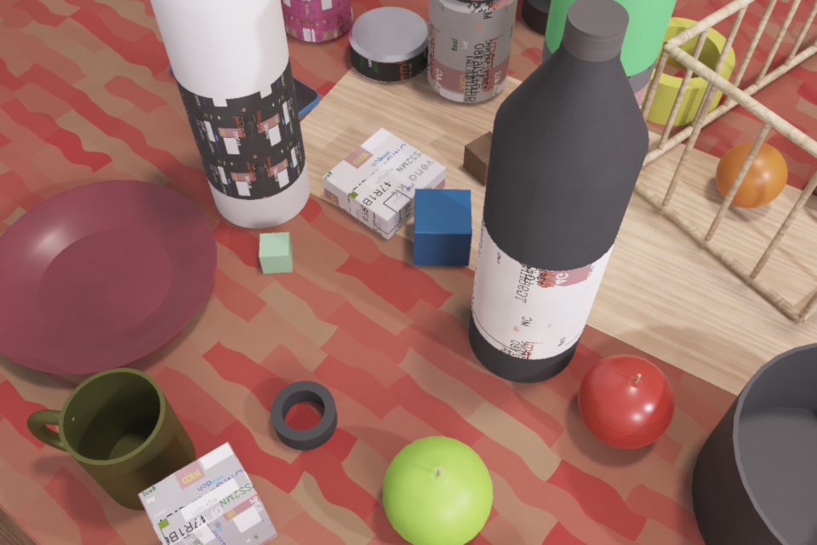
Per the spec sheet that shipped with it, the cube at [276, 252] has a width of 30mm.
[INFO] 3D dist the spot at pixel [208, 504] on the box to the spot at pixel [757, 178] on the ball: 567mm.
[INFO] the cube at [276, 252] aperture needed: 30mm.
